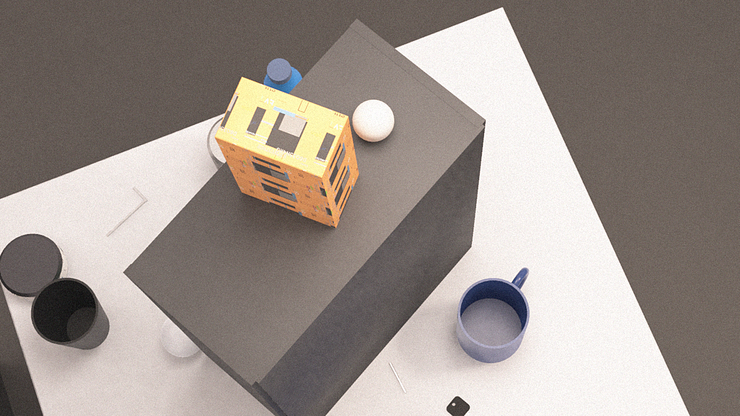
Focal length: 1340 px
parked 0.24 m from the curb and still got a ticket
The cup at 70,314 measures 0.1 m across.
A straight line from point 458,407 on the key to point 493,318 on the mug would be 0.12 m long.
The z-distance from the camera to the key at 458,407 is 1.7 m.
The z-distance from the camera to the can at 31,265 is 1.74 m.
